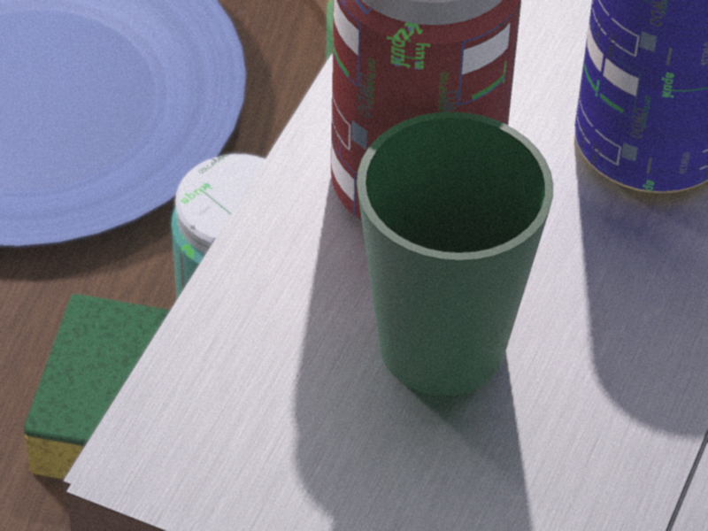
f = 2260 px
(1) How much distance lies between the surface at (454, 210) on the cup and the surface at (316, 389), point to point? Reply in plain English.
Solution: About 8.6 cm apart.
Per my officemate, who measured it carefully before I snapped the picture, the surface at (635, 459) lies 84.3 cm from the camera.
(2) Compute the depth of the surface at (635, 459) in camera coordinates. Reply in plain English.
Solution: The camera is 84.3 cm from the surface at (635, 459).
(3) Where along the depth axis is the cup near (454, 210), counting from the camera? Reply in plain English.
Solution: It's 85.4 cm away.
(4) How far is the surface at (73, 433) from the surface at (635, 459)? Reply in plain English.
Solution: I get 40.2 cm.
